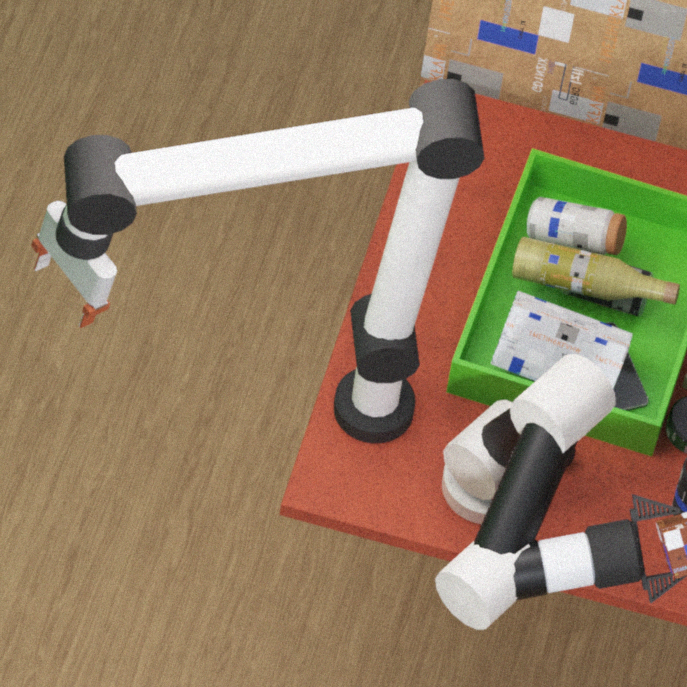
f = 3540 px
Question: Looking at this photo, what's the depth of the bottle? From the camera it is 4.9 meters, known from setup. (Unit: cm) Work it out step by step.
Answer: Distance from the camera = 490.0 cm (as stated)
So the depth is 490.0 cm.
